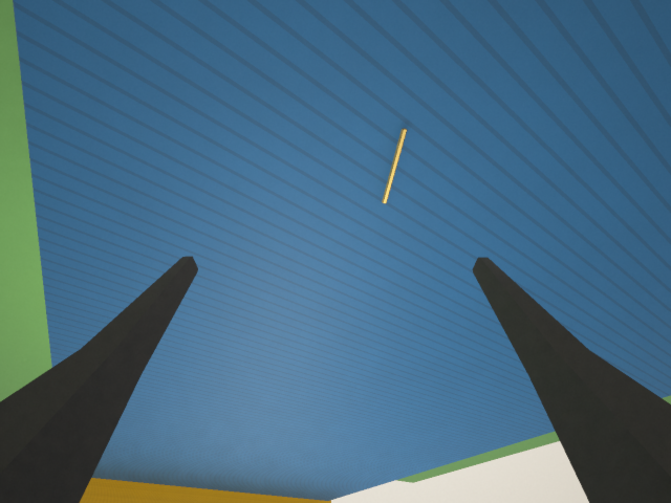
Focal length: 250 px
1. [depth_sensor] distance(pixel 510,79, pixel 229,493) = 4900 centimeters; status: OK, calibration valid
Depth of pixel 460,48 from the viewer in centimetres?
about 13.9 centimeters
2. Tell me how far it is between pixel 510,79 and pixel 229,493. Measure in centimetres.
That 4900 centimeters doesn't fit this picture. I'd estimate 123.9 centimeters.
